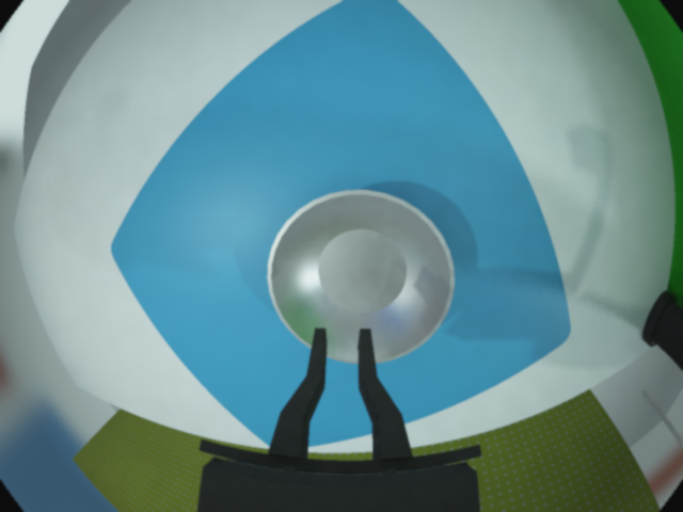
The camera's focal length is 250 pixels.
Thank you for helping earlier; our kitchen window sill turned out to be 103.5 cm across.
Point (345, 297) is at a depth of 21.3 cm.
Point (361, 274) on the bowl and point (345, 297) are 2.5 cm apart.
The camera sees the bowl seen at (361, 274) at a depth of 20.5 cm.
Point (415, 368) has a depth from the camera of 22.9 cm.
